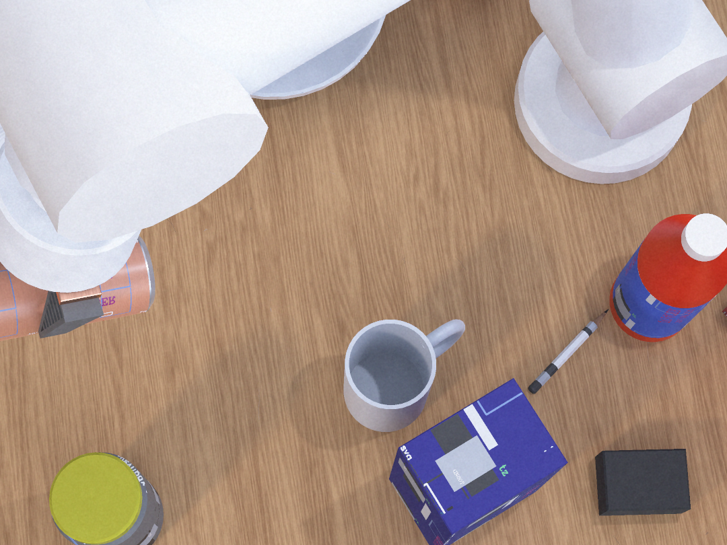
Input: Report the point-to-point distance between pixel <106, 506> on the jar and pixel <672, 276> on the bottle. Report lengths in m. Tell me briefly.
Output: Around 0.419 metres.
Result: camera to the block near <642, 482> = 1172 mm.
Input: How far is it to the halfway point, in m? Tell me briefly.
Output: Going by the figure you gave, it's 0.586 metres.
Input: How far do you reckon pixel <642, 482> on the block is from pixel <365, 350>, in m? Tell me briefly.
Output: 0.242 metres
